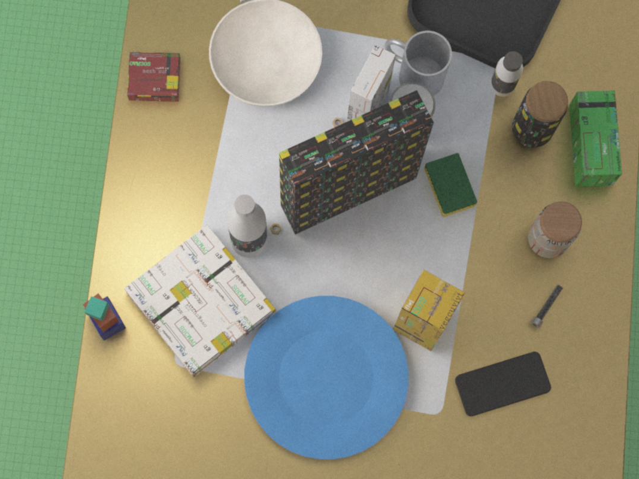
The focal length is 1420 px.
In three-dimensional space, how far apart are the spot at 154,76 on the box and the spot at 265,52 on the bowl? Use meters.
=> 0.19 m
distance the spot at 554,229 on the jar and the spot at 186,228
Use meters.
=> 0.6 m
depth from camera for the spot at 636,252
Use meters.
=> 3.05 m
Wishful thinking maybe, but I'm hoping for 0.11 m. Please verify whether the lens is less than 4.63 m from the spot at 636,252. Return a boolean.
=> true
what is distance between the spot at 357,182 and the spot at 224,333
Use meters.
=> 0.32 m
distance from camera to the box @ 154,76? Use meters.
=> 2.36 m
